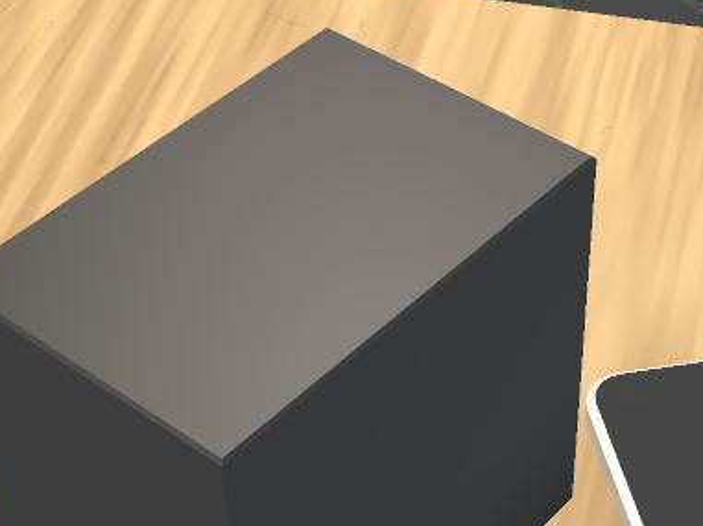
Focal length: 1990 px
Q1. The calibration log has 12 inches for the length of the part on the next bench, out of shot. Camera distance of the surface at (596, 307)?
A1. The depth is 20 inches.

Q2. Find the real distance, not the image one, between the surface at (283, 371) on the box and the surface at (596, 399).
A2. I'd say 5 inches.

